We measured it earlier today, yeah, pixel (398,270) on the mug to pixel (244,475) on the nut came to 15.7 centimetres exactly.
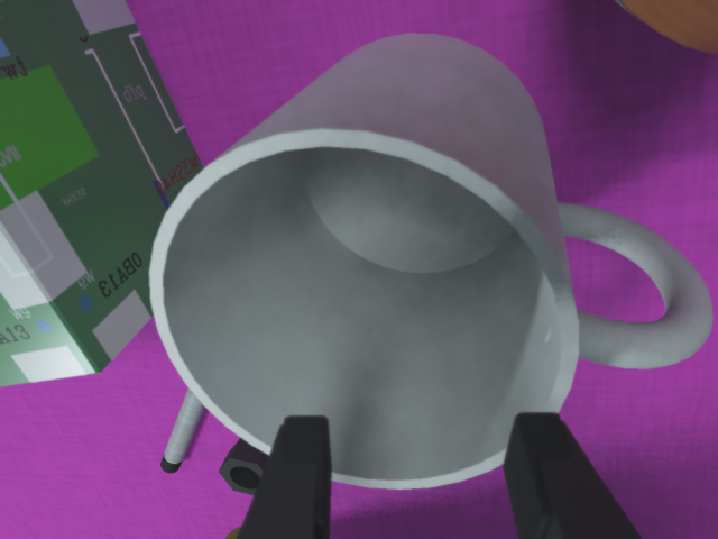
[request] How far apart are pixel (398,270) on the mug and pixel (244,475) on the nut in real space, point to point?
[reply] 15.7 centimetres
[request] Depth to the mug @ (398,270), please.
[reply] 22 centimetres
